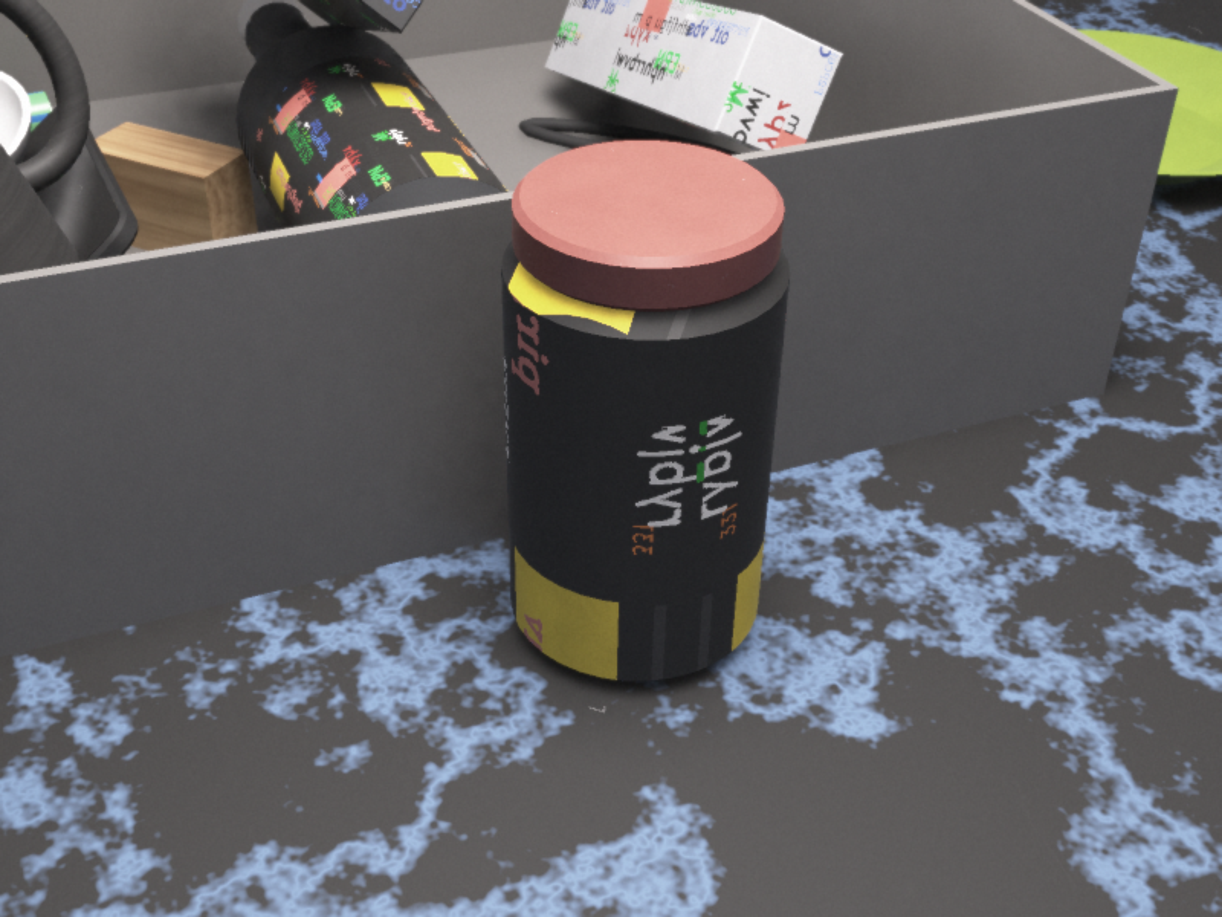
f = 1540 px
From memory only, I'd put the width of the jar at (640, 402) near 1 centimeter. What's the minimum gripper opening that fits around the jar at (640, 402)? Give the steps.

Depth ≈ 40.9 cm
Endpoints: (506, 411), (776, 411)
Apparent size = 776 - 506 = 270 px
True size = depth · apparent size / focal length = 40.9 · 270 / 1540 = 7.2 cm
